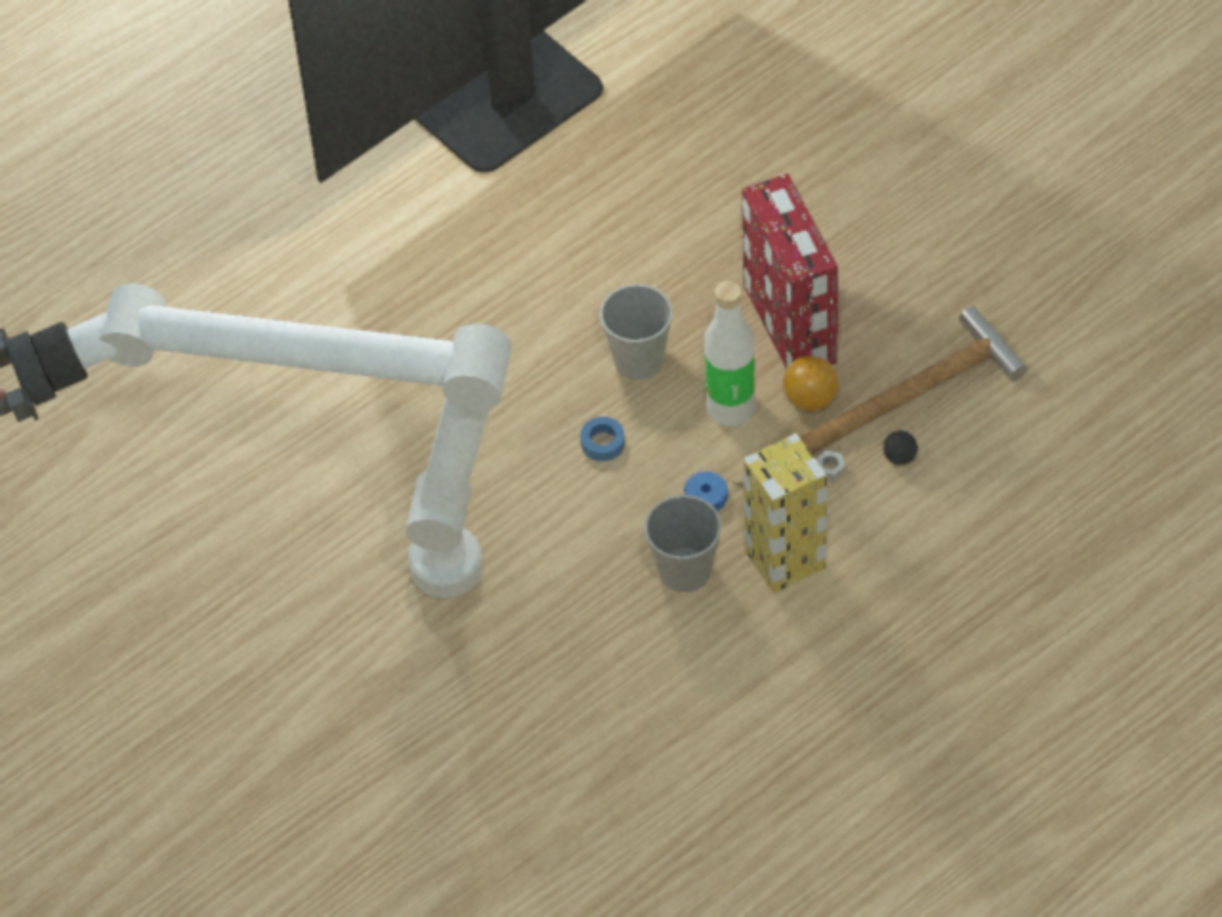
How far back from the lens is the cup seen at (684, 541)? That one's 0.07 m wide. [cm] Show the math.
Real span = 7.0 cm (from the question)
Endpoints: (650, 543), (716, 543)
Apparent span = 716 − 650 = 66 px
Focal length ≈ 3850 px
Distance from the camera = focal length × real span / apparent span = 3850 × 7.0 / 66 = 408.3 cm
